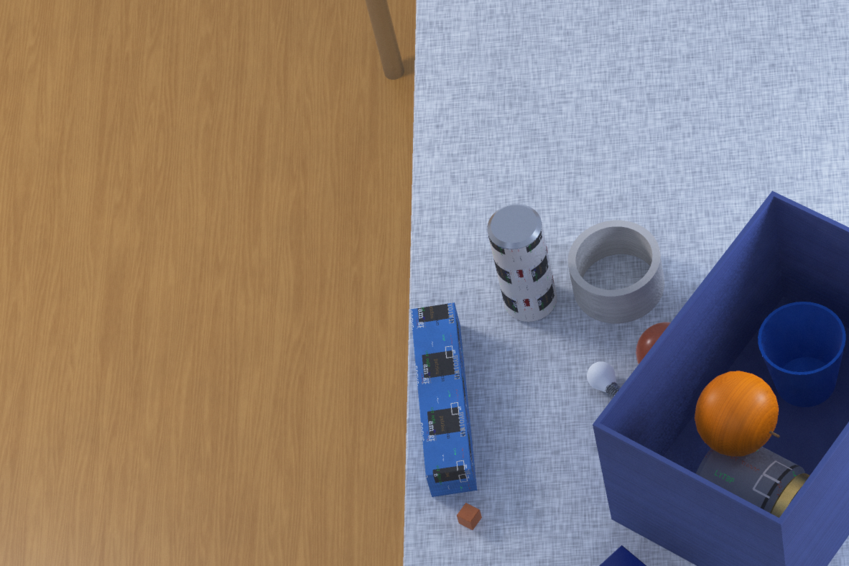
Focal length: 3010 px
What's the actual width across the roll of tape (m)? about 0.09 m
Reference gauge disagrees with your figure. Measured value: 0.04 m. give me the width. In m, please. 0.04 m
